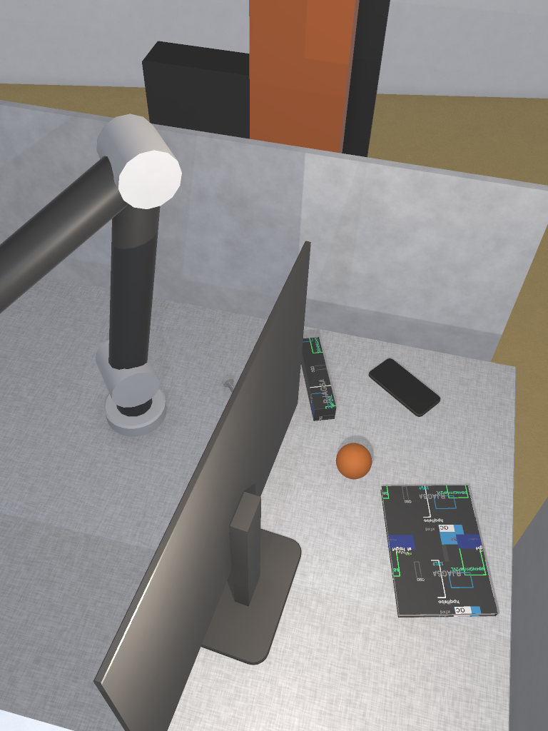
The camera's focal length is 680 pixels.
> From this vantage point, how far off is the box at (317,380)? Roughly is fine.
Roughly 138 centimeters from the viewpoint.
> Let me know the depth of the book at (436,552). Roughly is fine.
It's about 118 centimeters away.
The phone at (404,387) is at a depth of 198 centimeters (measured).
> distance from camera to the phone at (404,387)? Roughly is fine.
It's 198 centimeters away.
